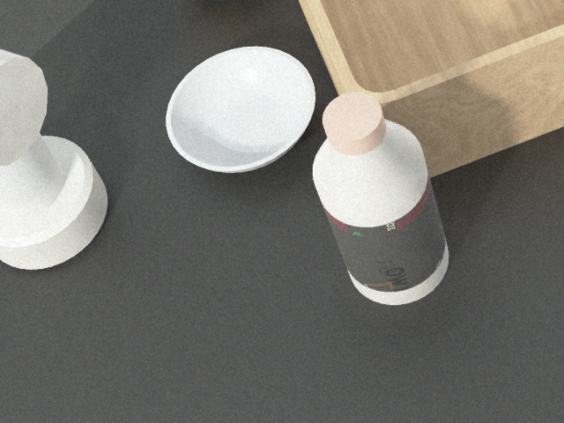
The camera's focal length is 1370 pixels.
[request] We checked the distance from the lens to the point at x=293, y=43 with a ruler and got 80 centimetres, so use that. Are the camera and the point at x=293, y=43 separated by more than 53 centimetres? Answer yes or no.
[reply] Yes
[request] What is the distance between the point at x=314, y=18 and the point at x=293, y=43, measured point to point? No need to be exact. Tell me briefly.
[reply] 9 centimetres
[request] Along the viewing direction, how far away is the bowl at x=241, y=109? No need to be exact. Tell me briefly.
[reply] 78 centimetres from the camera.
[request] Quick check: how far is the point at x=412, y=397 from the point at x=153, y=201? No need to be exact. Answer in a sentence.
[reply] I get 19 centimetres.
